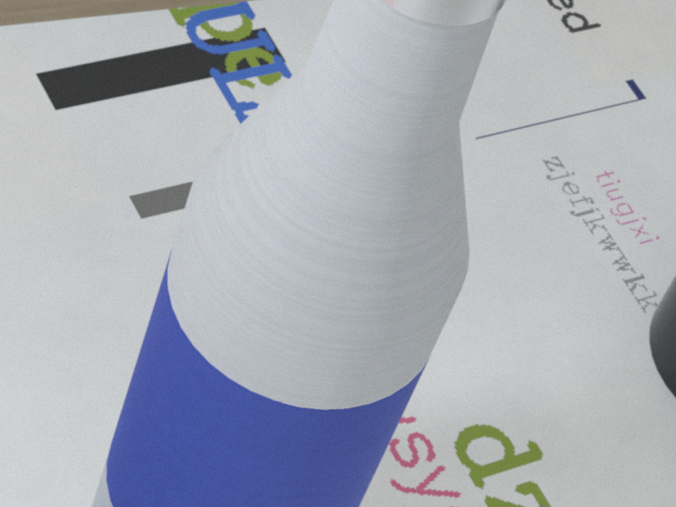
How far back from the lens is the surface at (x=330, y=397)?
About 47.9 cm from the camera.
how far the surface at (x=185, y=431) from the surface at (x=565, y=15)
approx 29.5 cm
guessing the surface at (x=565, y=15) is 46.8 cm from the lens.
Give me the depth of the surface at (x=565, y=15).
The camera is 75.1 cm from the surface at (x=565, y=15).
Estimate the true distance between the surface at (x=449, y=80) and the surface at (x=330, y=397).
8.1 cm or so.
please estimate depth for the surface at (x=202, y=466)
Estimated at 50.5 cm.
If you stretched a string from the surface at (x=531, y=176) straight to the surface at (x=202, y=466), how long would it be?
I get 22.7 cm.
